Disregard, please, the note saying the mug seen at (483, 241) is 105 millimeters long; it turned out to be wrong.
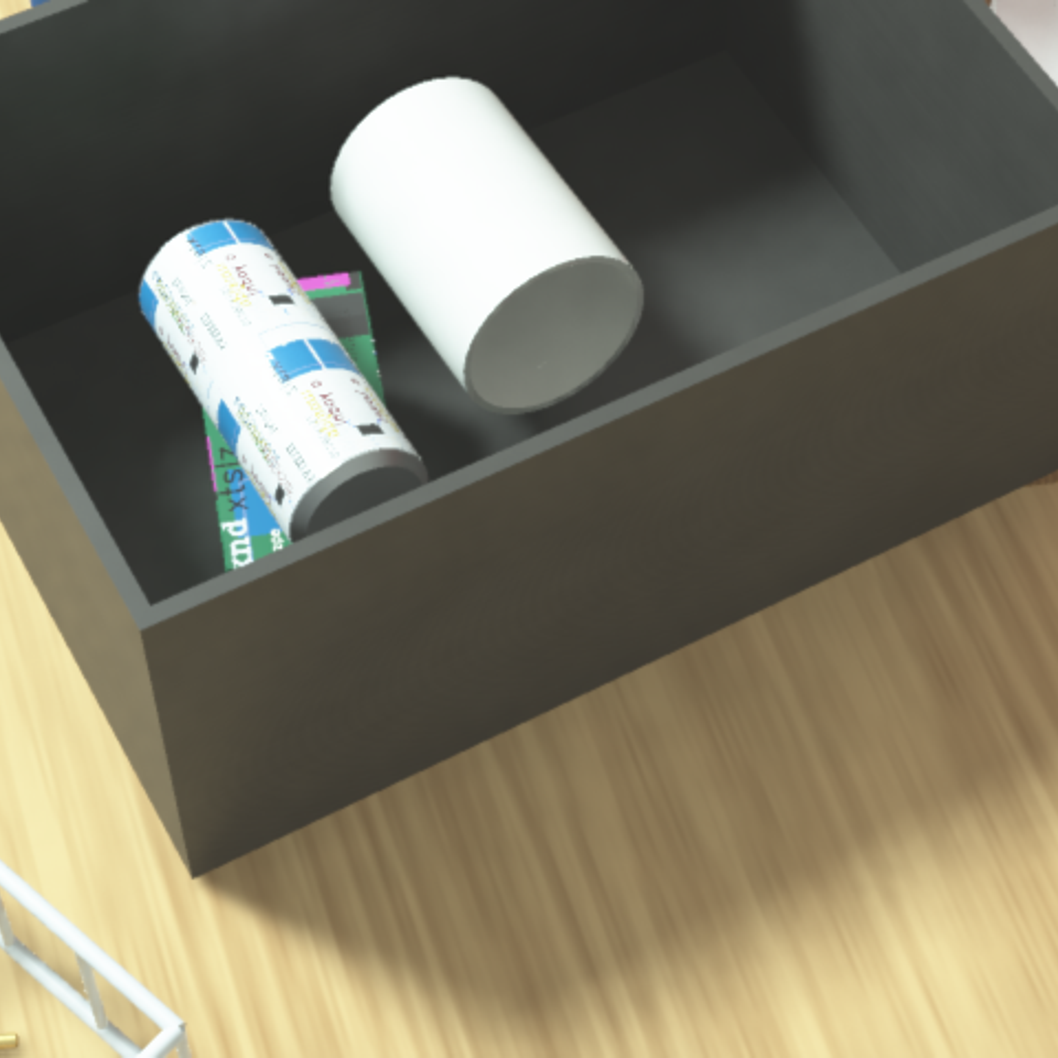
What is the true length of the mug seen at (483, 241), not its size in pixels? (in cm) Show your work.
Depth ≈ 109.9 cm
Endpoints: (386, 104), (588, 382)
Size in pixels = √((588 - 386)² + (382 - 104)²) = 344 px
Focal length ≈ 2880 px
Actual size = depth · size in pixels / focal length = 109.9 · 344 / 2880 = 13.1 cm
